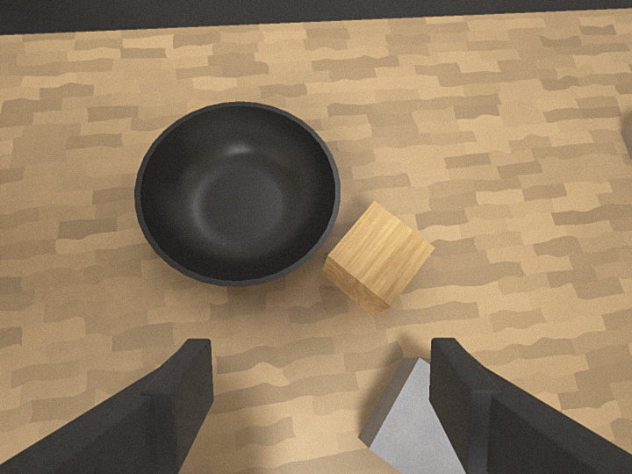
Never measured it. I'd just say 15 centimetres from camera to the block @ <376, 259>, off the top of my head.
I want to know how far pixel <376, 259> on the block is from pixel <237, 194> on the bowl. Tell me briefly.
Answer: About 9.3 centimetres apart.
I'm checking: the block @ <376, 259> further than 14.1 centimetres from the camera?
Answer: yes
